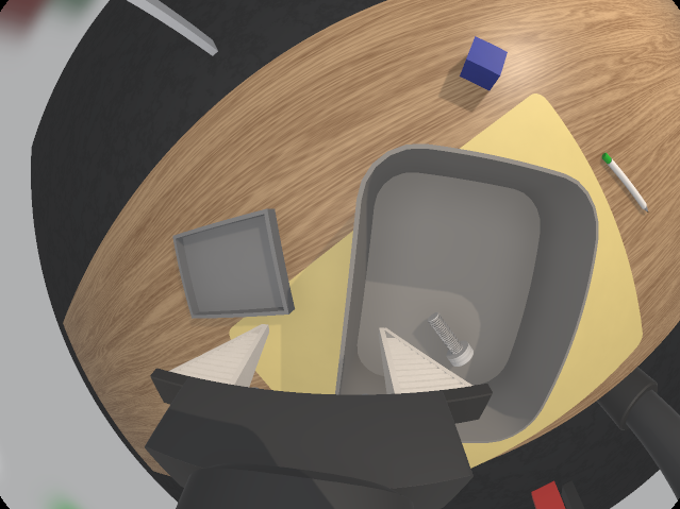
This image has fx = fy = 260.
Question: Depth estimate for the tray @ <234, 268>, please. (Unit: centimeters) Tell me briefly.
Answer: The camera depth at the tray @ <234, 268> is 25 cm.

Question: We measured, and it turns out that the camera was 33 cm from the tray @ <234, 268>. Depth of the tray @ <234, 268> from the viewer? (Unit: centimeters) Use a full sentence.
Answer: The distance from the camera to the tray @ <234, 268> is 33 cm.

